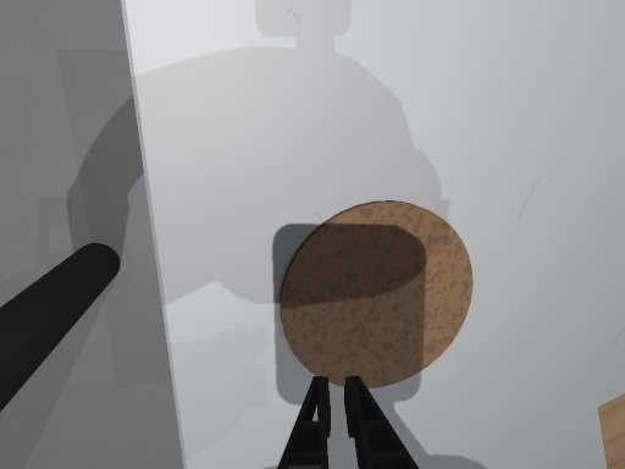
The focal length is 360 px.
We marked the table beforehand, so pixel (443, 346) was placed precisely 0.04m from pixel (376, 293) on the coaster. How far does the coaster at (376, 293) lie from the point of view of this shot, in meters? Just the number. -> 0.136
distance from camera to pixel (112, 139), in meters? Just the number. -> 0.546
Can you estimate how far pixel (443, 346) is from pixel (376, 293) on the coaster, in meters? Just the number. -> 0.04
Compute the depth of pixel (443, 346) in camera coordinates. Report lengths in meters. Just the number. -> 0.148
